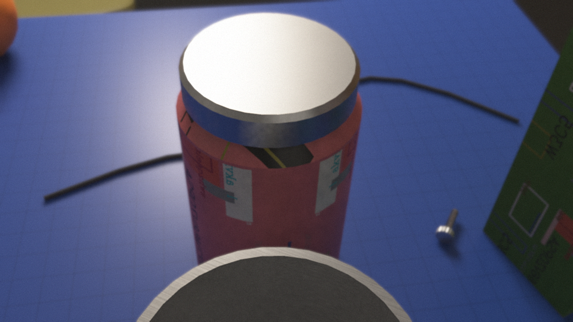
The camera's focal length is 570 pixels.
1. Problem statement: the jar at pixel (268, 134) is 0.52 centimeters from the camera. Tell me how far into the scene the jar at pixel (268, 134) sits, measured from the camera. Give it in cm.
0.52 centimeters can't be right. It looks like about 18.6 centimeters.
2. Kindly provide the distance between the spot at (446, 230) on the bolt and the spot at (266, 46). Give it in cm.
14.9 centimeters
